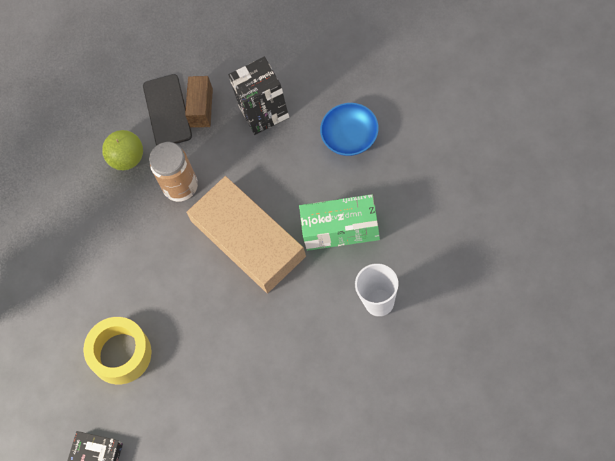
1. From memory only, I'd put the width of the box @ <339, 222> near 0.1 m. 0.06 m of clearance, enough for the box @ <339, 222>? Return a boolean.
false
